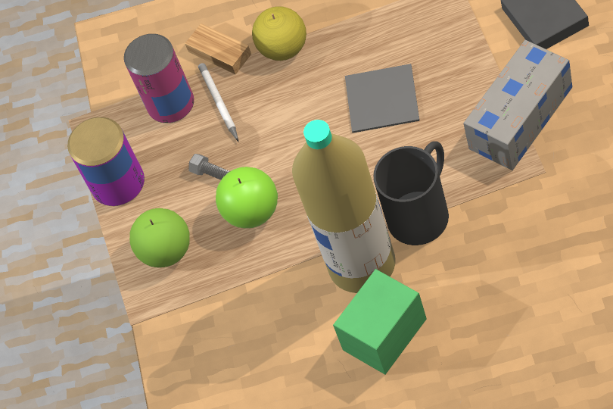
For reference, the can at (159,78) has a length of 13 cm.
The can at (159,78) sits 248 cm from the camera.
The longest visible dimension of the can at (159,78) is 13 cm.
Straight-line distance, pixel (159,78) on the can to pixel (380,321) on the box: 46 cm.
